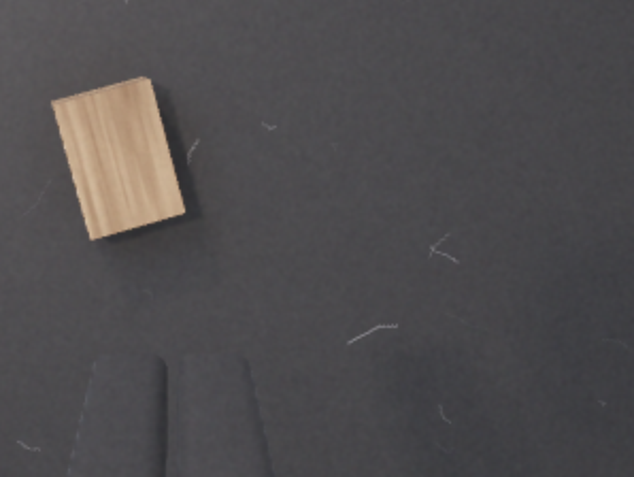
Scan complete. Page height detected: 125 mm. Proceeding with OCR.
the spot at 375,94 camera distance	323 mm.
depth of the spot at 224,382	104 mm.
